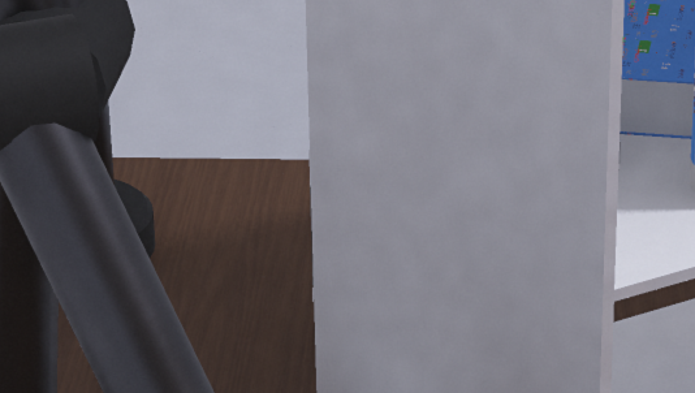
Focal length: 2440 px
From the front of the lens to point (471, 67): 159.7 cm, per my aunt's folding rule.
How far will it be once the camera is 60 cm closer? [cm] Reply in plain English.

That would be 99.7 cm.

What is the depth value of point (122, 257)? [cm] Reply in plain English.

The camera is 140.4 cm from point (122, 257).

